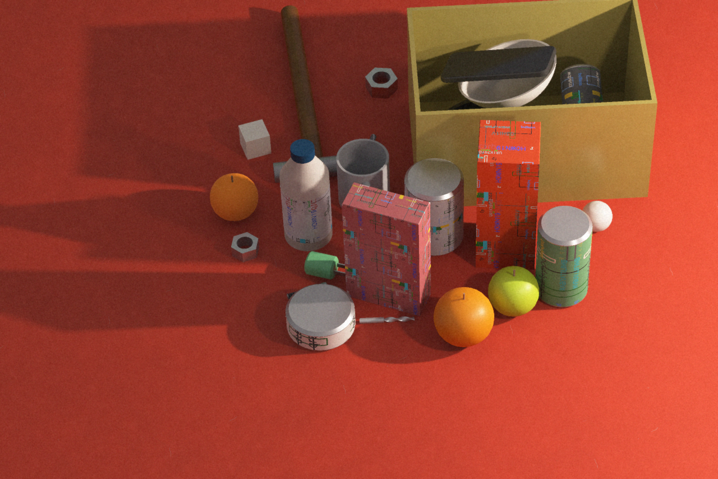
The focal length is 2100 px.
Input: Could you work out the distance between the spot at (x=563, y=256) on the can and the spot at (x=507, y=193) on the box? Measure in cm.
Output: 10
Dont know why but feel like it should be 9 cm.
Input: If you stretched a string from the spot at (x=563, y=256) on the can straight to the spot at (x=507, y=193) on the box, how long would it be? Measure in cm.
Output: 10
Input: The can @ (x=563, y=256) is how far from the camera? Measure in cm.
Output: 254
